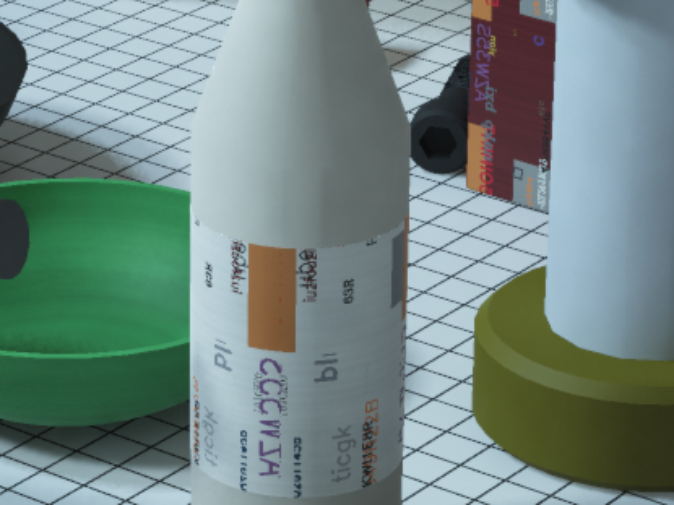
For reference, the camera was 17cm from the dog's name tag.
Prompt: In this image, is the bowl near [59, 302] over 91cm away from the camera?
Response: yes

